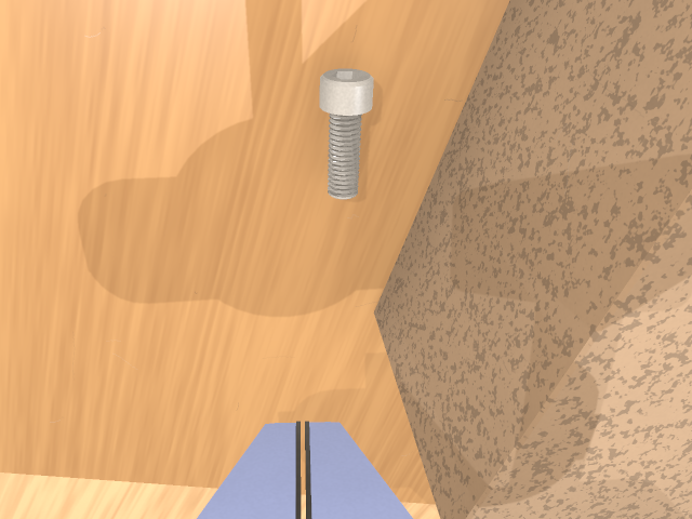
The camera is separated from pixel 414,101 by 186 mm.
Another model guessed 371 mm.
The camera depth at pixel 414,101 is 186 mm.
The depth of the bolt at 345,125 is 175 mm.
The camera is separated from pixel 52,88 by 166 mm.
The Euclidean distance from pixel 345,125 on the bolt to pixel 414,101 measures 27 mm.
